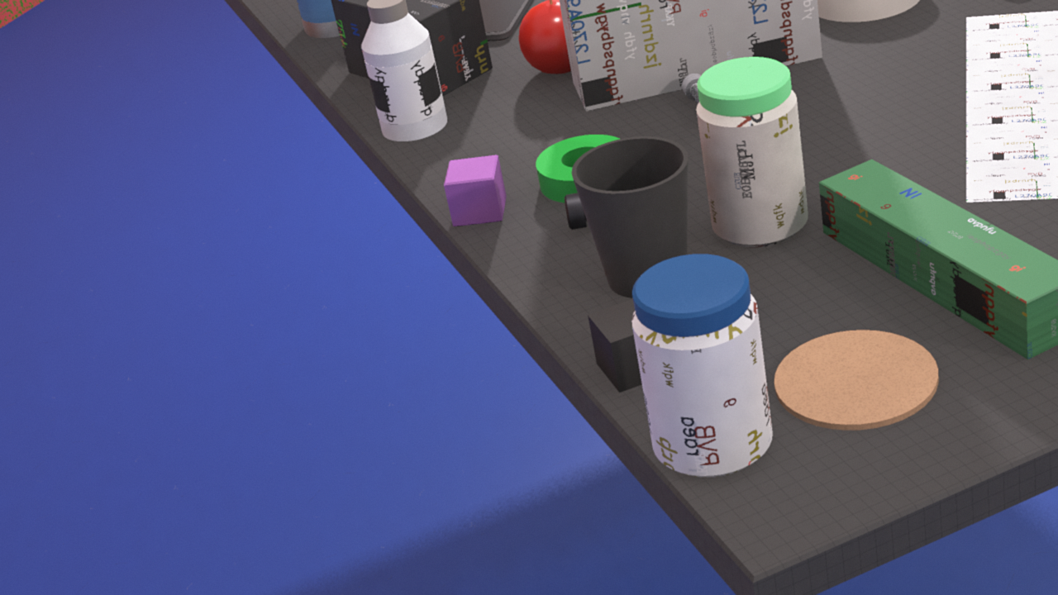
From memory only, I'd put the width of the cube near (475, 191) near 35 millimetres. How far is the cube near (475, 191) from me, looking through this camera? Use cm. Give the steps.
Real size ≈ 4.2 cm
Edges: (446, 194), (504, 187)
Apparent size = √((504 − 446)² + (194 − 187)²) = 58 px
Focal length ≈ 1710 px
Depth = focal length × real size / apparent size = 1710 × 4.2 / 58 = 123.8 cm
